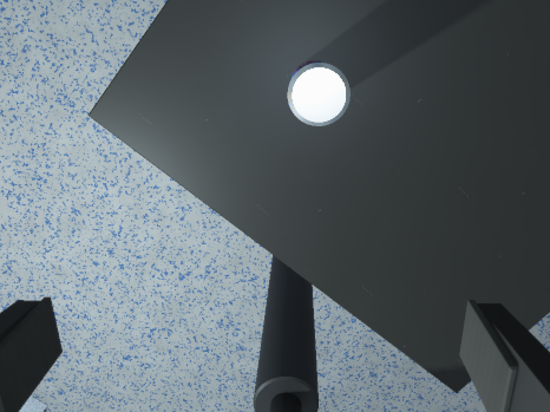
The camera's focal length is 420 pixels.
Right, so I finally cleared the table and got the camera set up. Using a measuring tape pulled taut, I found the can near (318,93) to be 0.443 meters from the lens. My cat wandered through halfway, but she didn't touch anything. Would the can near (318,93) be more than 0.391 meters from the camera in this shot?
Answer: Yes.
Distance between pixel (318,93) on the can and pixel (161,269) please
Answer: 1.368 meters.
